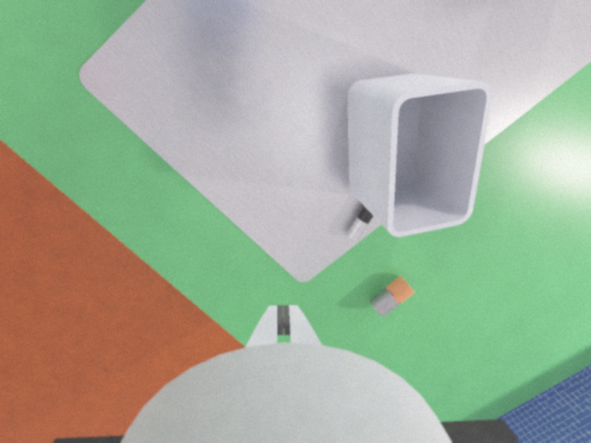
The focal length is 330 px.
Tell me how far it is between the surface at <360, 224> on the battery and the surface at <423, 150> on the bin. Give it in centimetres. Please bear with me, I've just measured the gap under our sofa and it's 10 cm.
around 10 cm
